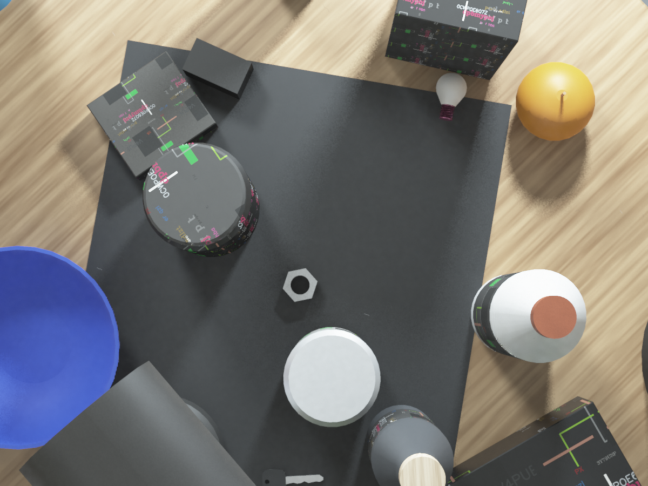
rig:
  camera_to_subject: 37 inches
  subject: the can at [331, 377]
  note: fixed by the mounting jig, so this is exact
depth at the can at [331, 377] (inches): 37
